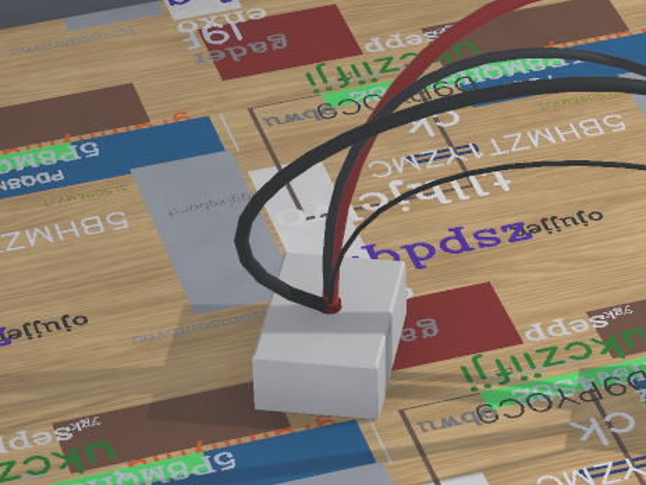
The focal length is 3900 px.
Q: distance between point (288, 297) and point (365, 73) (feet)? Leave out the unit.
1.3
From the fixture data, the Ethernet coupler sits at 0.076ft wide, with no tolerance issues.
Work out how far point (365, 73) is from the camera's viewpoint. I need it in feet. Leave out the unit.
9.7
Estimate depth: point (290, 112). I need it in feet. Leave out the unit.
9.6
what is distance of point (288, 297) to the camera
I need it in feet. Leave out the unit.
8.6
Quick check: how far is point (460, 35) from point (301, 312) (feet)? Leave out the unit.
0.8
